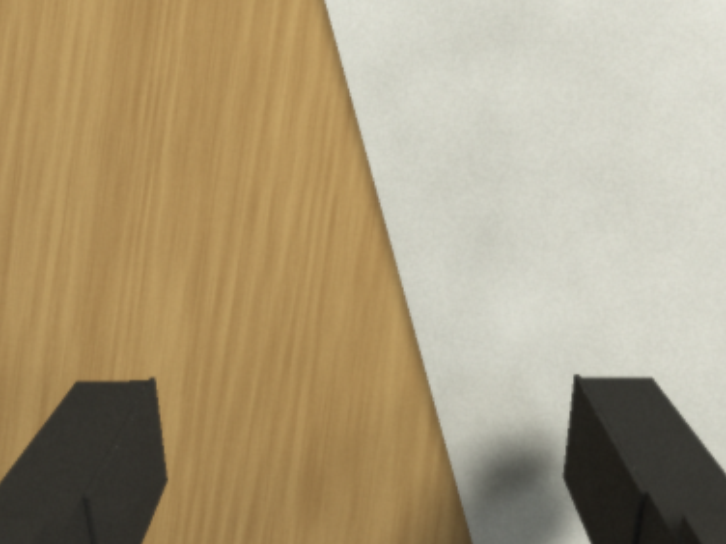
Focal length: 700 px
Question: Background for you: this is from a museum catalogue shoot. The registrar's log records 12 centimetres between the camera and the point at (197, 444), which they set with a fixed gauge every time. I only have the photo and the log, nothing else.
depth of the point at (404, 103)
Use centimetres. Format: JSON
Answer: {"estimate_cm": 11.2}

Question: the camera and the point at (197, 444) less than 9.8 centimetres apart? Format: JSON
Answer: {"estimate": false}

